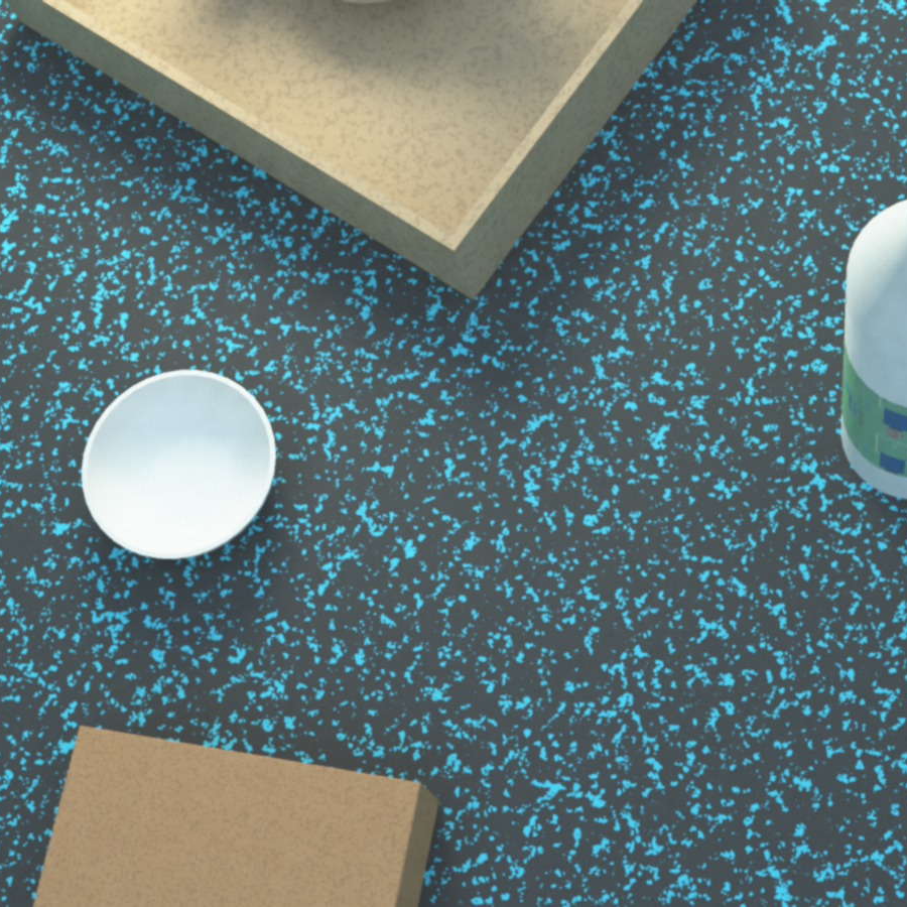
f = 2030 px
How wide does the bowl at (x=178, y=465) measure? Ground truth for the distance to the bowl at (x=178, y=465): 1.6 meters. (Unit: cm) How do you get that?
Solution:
Depth ≈ 160.0 cm (from the question)
Endpoints: (83, 464), (274, 464)
Span in pixels = 274 − 83 = 191 px
Real span = depth × span in pixels / focal length = 160.0 × 191 / 2030 = 15.1 cm
